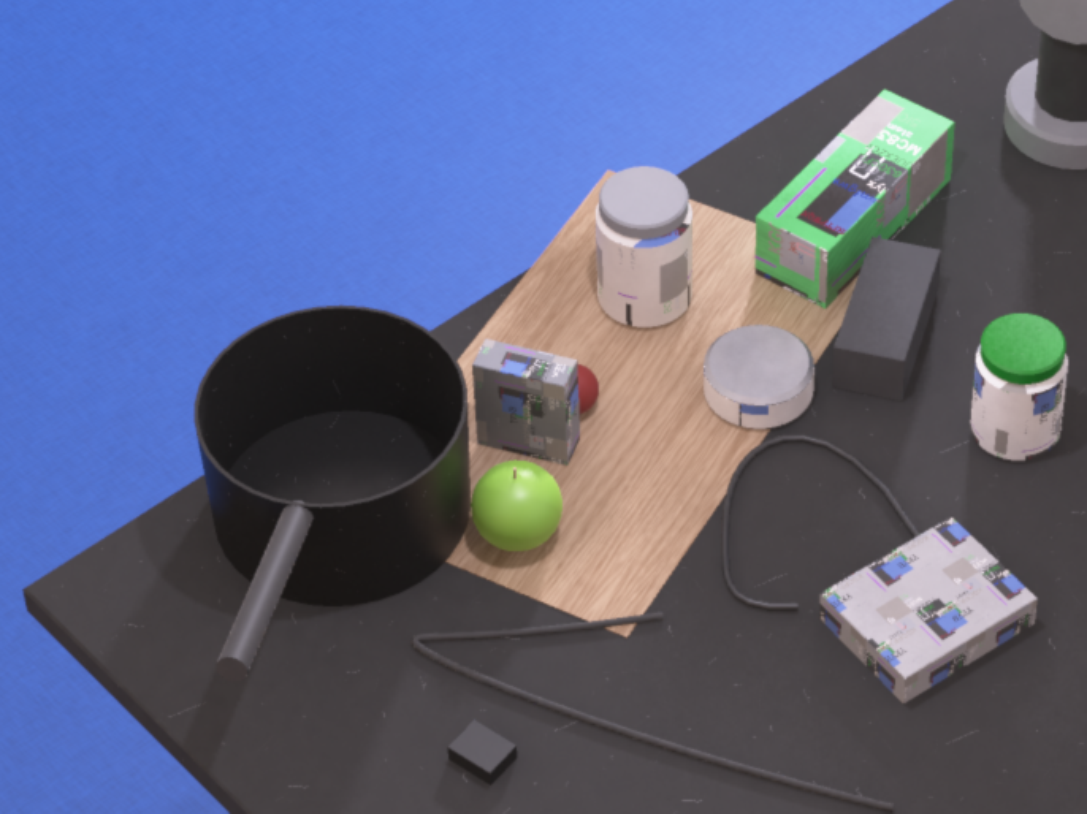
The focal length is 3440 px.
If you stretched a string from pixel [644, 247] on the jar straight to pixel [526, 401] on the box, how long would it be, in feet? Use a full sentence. A string stretched from pixel [644, 247] on the jar to pixel [526, 401] on the box would measure 0.5 feet.
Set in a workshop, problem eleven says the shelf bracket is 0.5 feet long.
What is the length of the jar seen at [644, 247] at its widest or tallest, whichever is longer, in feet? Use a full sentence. The longest visible dimension of the jar seen at [644, 247] is 0.4 feet.
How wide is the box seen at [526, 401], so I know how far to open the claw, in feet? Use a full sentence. The span of the box seen at [526, 401] from edge to edge is 0.3 feet.
